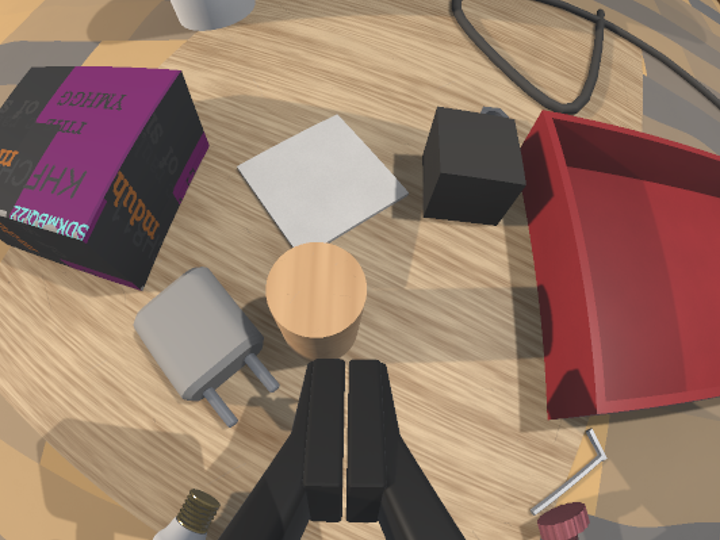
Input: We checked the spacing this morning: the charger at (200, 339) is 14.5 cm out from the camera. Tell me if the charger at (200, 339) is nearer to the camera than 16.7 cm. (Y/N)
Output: Y
